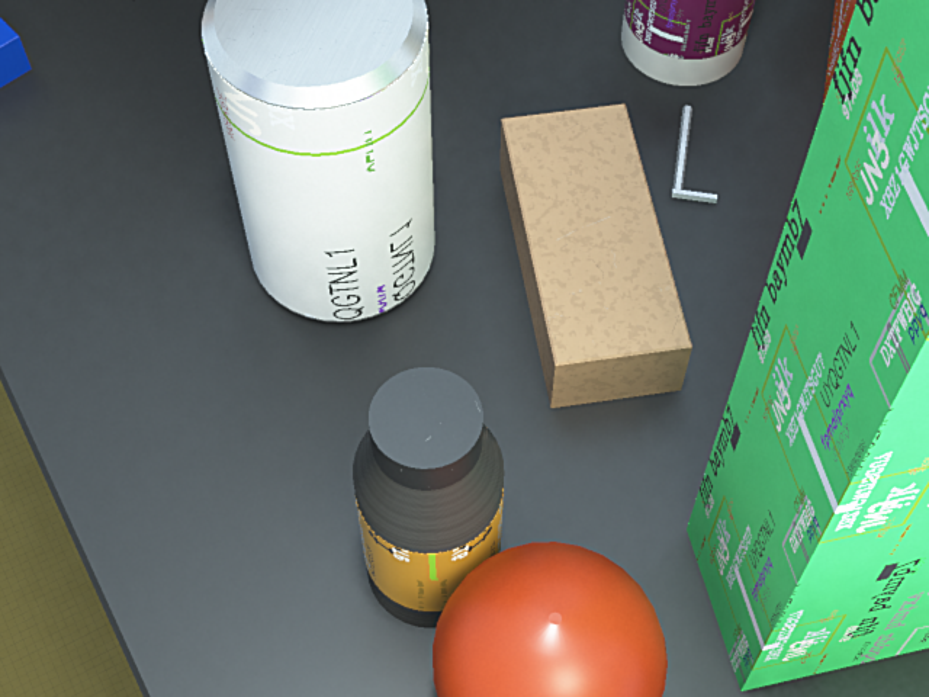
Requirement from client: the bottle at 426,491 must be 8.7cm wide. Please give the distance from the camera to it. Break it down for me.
Actual size ≈ 4.0 cm
Endpoints: (356, 498), (502, 498)
Apparent size = 502 − 356 = 146 px
Focal length ≈ 1450 px
Distance from the camera = focal length × actual size ÷ apparent size = 1450 × 4.0 ÷ 146 = 39.7 cm
